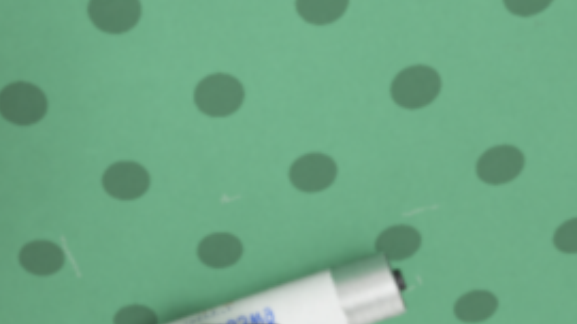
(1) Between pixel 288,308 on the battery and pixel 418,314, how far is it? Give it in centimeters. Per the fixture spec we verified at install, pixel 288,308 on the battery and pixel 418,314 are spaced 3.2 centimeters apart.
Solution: 3.2
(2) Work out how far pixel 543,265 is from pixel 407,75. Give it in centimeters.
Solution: 5.4
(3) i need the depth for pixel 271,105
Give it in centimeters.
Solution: 16.3
